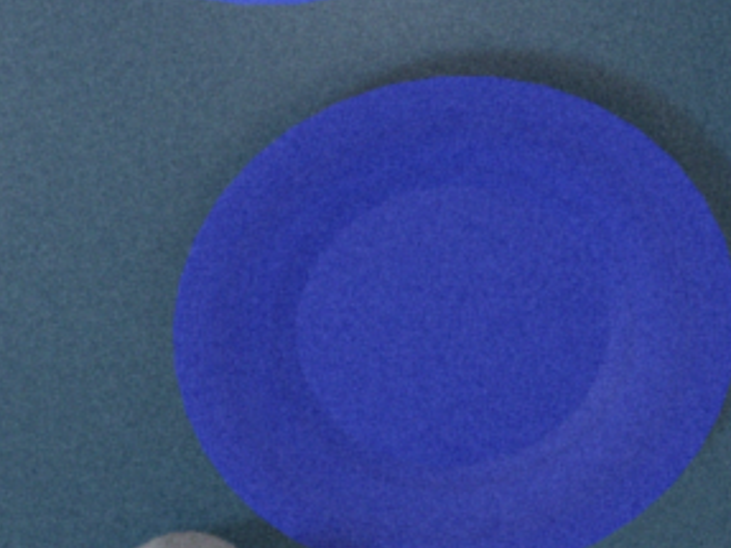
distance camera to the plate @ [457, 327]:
18.3in
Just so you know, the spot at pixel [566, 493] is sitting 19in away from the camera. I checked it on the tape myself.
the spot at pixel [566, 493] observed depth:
19in
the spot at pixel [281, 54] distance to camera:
16.6in
